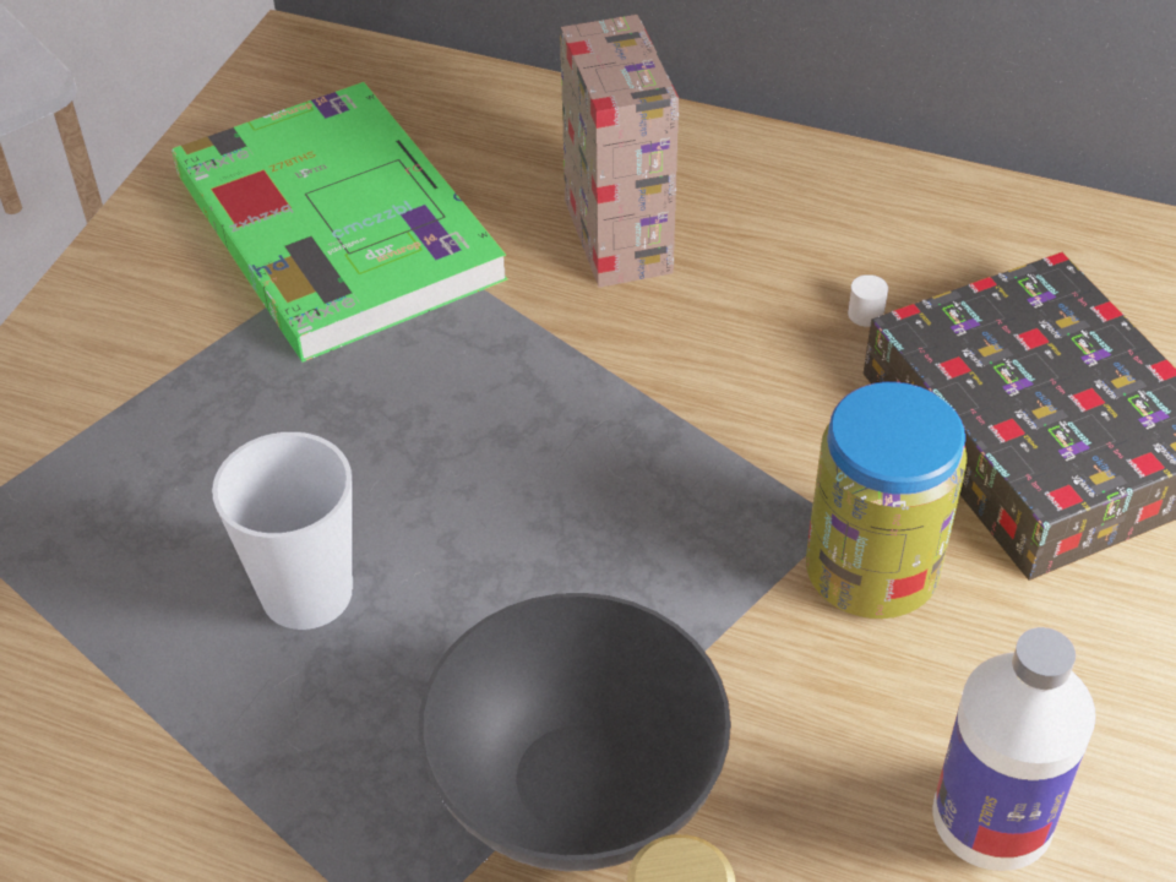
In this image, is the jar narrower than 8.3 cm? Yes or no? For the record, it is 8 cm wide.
yes

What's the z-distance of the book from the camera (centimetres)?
126.7

